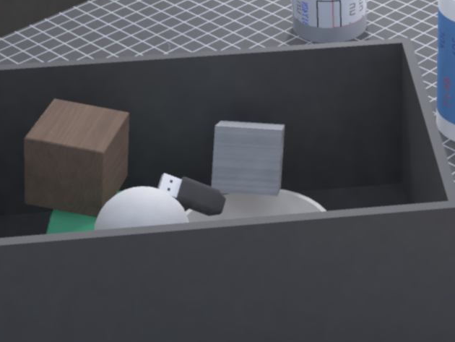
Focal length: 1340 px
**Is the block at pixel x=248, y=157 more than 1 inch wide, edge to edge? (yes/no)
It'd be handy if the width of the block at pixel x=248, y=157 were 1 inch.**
Yes

